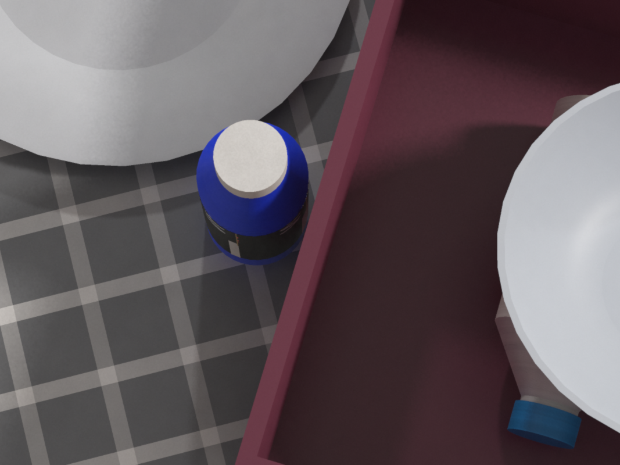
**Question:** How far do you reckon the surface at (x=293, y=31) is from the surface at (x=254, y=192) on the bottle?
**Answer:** 0.149 metres

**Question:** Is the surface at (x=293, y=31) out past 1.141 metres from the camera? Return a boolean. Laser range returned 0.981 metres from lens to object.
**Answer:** false

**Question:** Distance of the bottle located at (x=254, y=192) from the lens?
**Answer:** 0.849 metres

